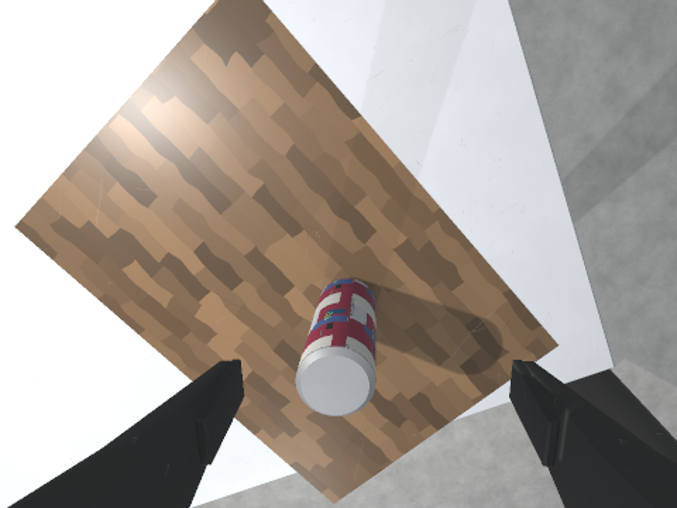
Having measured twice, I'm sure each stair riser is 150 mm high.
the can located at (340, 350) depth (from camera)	280 mm
